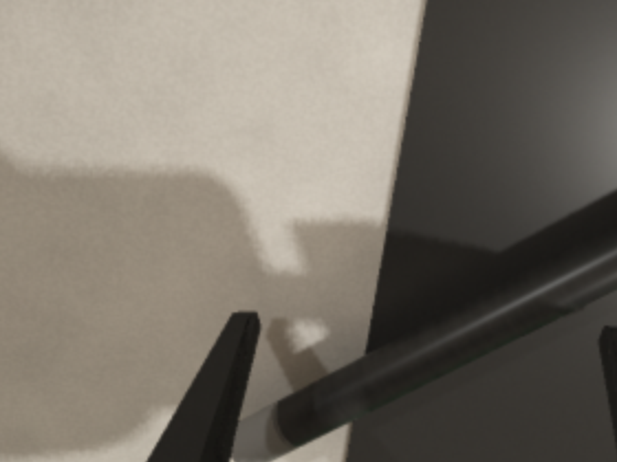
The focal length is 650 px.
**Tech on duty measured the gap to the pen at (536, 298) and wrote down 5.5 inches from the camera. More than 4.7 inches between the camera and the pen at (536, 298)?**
Yes

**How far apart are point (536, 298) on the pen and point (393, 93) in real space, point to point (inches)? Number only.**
2.2

